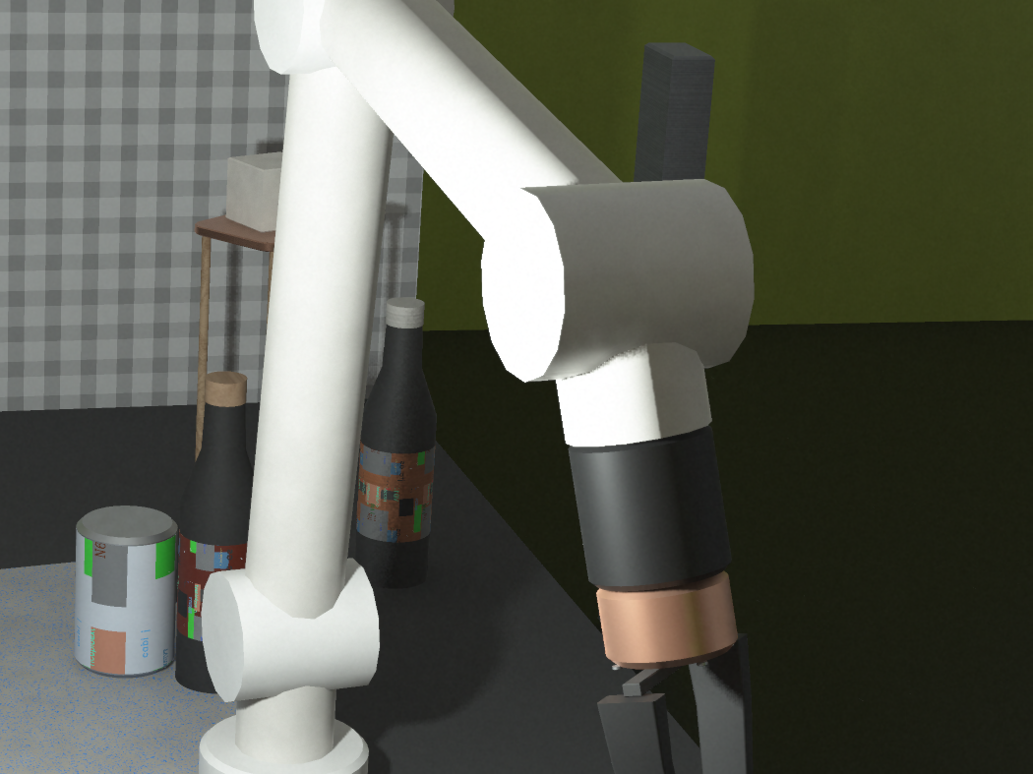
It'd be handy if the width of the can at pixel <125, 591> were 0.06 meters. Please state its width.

I'd put it at 0.07 meters.

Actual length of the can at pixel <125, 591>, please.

Around 0.13 meters, longest side.

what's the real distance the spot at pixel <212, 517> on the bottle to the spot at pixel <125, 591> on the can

0.09 meters

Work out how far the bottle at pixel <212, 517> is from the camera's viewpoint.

The camera is 1.84 meters from the bottle at pixel <212, 517>.

